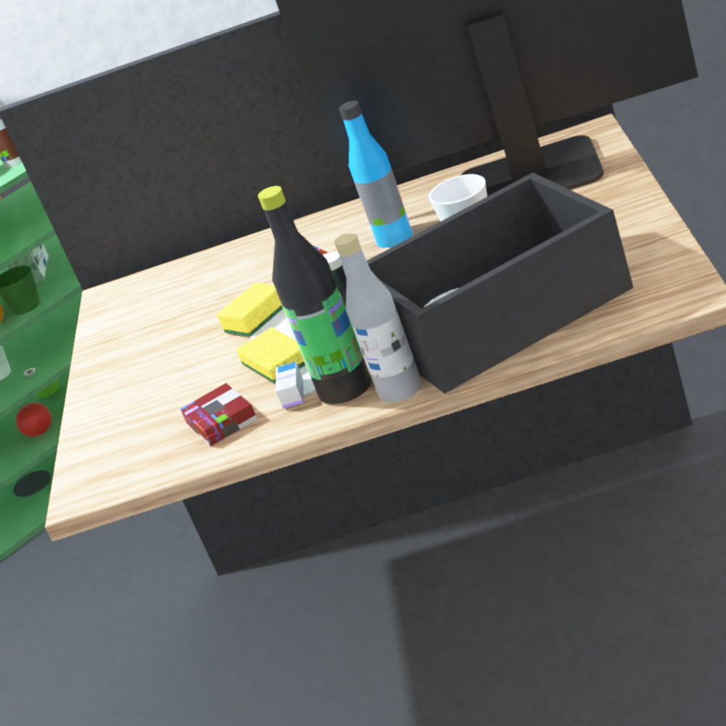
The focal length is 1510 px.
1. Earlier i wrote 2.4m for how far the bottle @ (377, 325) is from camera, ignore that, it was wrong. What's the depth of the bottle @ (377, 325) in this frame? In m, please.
1.91
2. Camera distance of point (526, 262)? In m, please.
1.92
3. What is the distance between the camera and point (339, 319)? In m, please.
1.95
